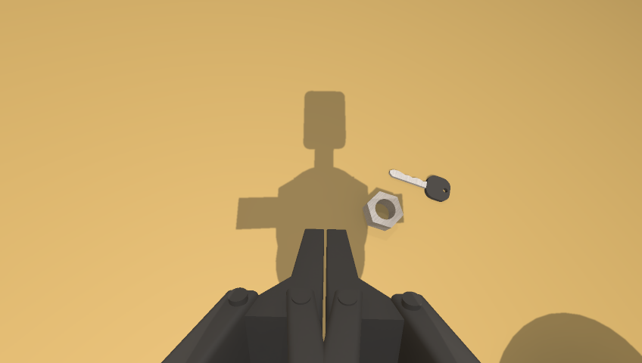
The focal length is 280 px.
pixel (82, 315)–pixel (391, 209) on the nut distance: 22 cm.
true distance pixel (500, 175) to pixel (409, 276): 13.3 cm.
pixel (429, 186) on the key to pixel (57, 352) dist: 27.7 cm.
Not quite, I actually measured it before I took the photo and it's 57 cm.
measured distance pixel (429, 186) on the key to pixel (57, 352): 57 cm.
